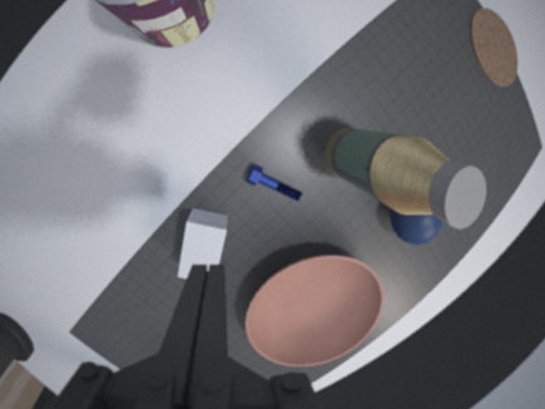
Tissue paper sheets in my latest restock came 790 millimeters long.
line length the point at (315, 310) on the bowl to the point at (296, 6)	308 millimeters.
